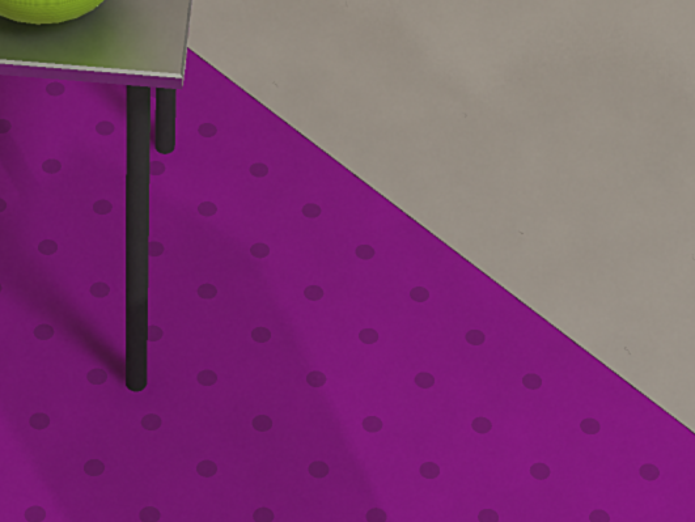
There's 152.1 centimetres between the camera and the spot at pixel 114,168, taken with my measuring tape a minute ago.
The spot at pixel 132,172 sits 129.7 centimetres from the camera.
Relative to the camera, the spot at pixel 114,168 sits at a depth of 152.1 centimetres.
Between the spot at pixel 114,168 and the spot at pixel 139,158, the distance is 23.4 centimetres.
